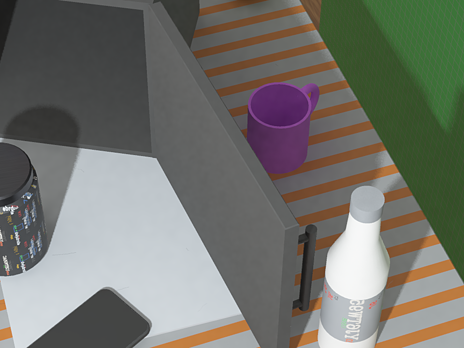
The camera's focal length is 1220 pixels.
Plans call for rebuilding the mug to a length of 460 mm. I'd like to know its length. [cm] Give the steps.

Depth: about 140.3 cm
Edges: (281, 173), (284, 83)
Apparent size = sqrt((284 - 281)^2 + (173 - 83)^2) = 90 px
Real size = depth * apparent size / focal length = 140.3 * 90 / 1220 = 10.4 cm
